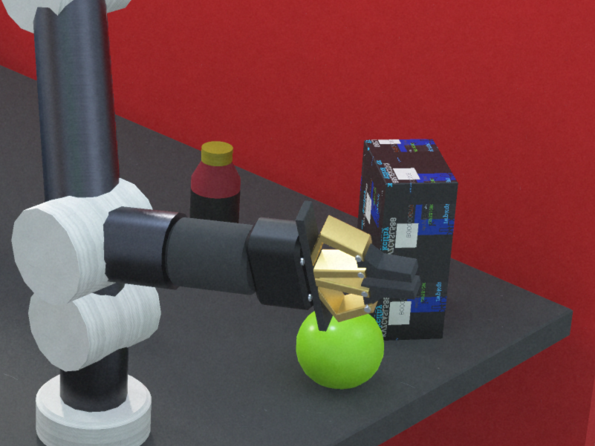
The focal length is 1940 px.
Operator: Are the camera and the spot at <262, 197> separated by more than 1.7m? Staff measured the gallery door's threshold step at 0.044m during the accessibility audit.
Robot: Yes
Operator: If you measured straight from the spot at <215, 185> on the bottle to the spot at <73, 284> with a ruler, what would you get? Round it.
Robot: I'd say 0.5m.
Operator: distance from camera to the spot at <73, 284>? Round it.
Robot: Its depth is about 1.3m.
